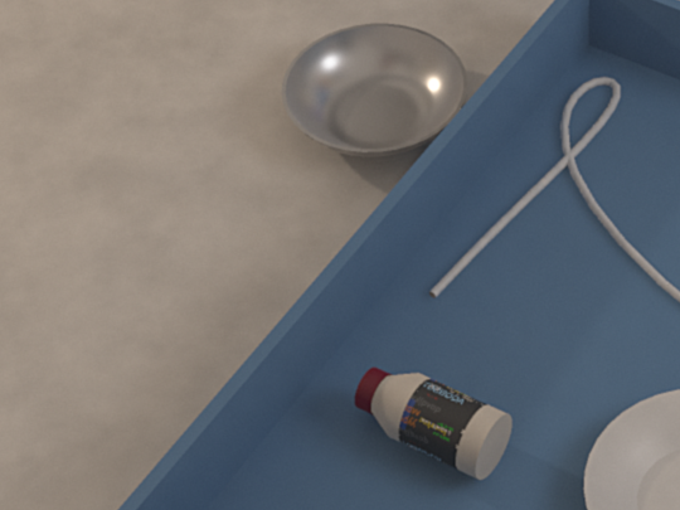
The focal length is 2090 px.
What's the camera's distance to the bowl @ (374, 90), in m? 1.63
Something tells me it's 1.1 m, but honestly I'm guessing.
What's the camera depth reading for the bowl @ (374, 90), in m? 1.63
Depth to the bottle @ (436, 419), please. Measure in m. 1.36
